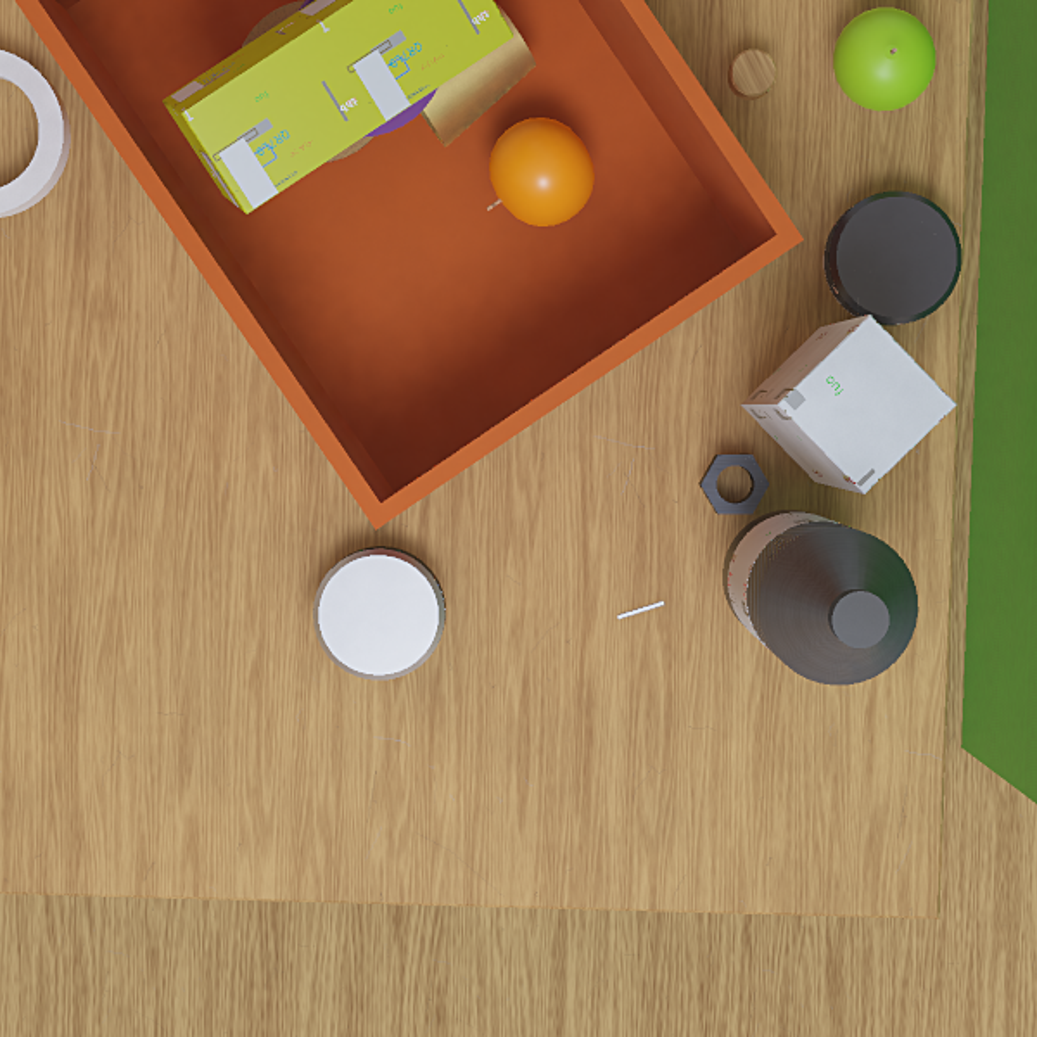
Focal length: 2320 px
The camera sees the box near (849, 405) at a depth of 1.31 m.
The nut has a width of 0.04 m.
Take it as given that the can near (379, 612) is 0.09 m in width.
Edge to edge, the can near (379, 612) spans 0.09 m.
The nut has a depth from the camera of 1.58 m.
